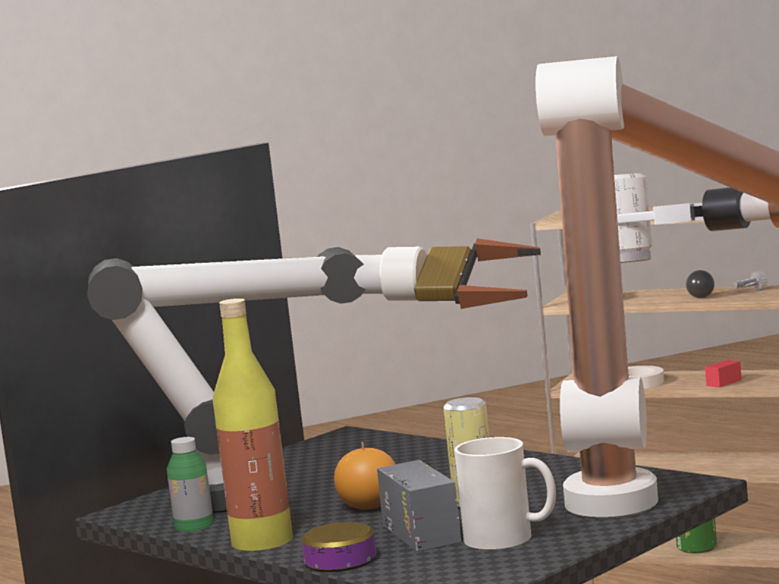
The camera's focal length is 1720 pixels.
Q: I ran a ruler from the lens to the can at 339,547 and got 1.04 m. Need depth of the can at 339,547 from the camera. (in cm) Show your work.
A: Depth ~ 104.0 cm (given)
There's nothing to calculate: the depth is 104.0 cm.
